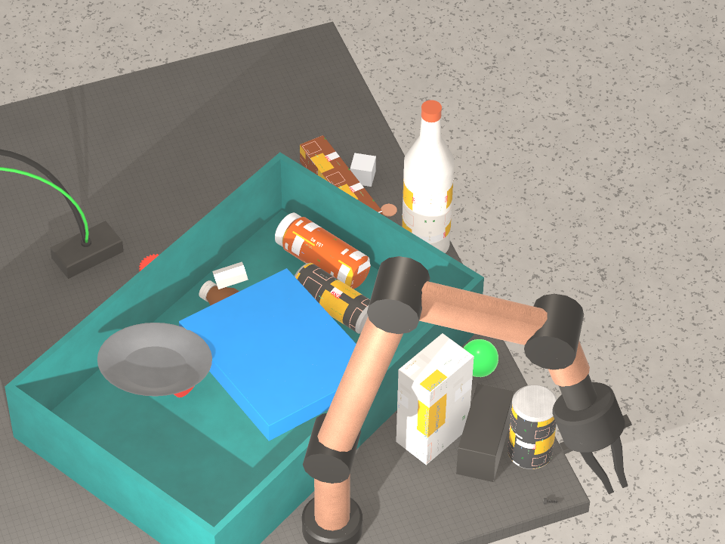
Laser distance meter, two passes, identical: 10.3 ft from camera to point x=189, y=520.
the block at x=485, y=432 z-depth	10.8 ft
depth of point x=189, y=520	10.3 ft
